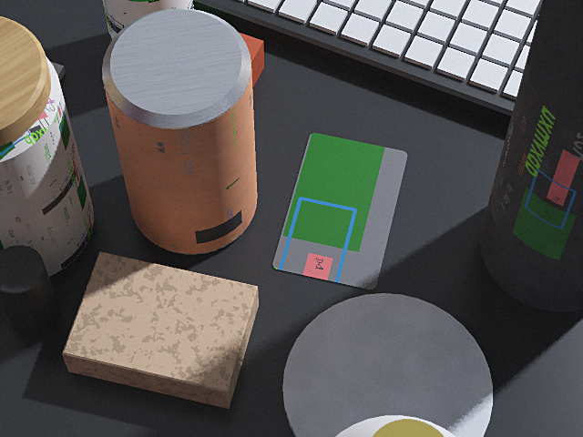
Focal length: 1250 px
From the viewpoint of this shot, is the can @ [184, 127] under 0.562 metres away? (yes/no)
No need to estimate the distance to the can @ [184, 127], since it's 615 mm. no
